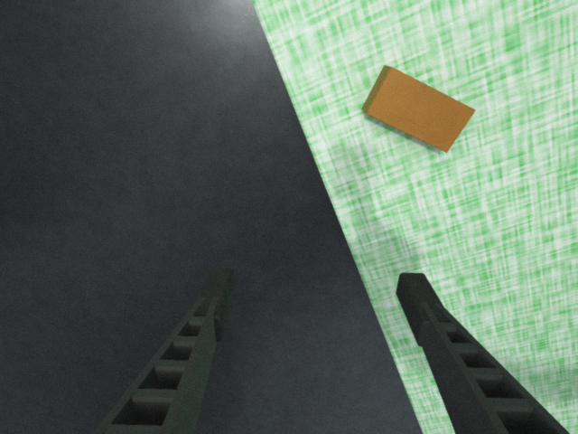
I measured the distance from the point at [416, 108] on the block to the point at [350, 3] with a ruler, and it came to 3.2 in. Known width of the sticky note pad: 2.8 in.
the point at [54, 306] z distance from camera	51.5 in
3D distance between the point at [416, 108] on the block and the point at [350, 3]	3.2 in
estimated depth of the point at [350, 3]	8.5 in
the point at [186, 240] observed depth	45.4 in
